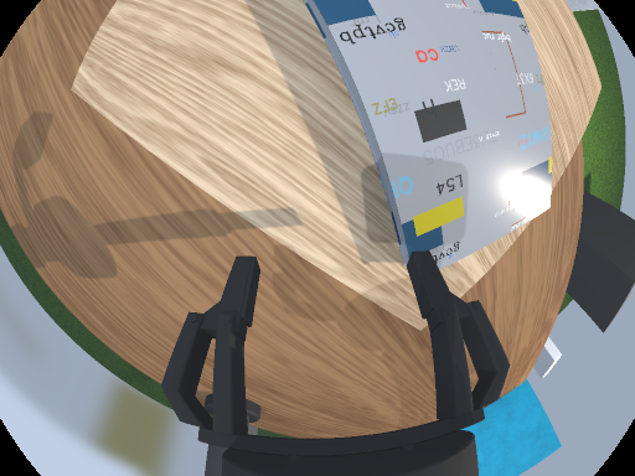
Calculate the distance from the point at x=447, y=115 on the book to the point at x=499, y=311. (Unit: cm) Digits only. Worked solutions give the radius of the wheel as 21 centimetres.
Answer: 25.3
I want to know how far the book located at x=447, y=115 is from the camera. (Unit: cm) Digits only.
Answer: 9.4
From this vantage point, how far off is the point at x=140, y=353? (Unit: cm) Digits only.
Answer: 20.9
